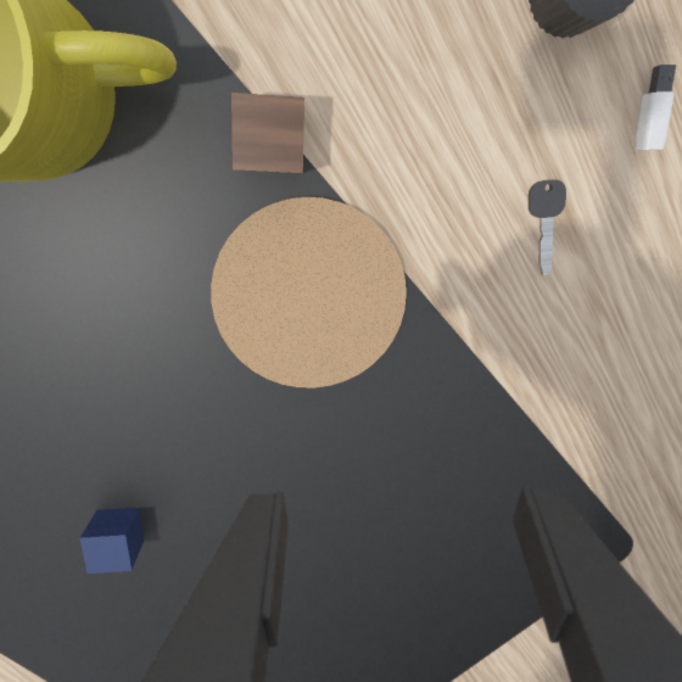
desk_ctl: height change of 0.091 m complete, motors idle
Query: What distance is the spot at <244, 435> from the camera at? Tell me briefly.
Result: The depth at the spot at <244, 435> is 0.292 m.
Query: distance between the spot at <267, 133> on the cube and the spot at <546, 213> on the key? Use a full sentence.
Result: Measured in 3D, the distance from the spot at <267, 133> on the cube to the spot at <546, 213> on the key is 0.148 m.
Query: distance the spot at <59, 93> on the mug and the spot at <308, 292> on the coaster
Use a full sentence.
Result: In the real scene, the spot at <59, 93> on the mug and the spot at <308, 292> on the coaster are separated by 0.134 m, point to point.
